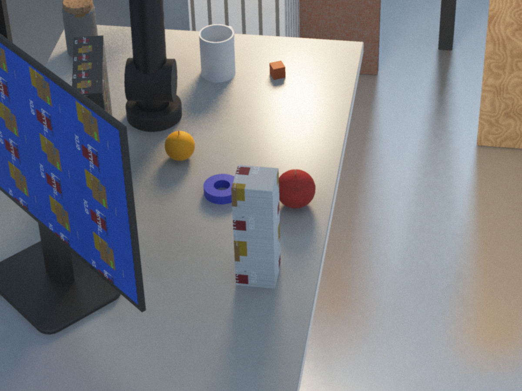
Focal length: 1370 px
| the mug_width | 0.07 meters. |
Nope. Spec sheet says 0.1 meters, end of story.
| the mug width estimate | 0.1 meters. |
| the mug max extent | 0.17 meters. |
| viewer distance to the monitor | 3.03 meters. |
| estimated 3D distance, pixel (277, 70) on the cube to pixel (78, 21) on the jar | 0.61 meters. |
